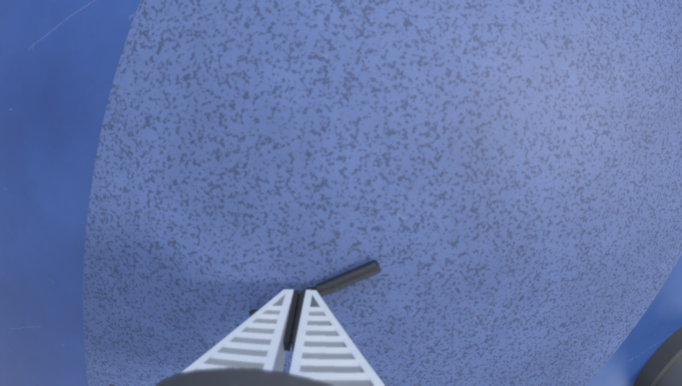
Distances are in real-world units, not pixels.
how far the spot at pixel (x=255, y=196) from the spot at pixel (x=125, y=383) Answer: ~18.1 cm.
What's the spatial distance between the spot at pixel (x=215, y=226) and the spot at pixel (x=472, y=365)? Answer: ~16.2 cm.
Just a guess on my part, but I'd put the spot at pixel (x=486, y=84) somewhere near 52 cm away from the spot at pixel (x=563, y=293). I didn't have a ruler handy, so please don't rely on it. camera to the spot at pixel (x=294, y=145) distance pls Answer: ~13.9 cm.
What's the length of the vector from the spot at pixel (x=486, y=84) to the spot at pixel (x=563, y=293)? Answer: ~12.5 cm.
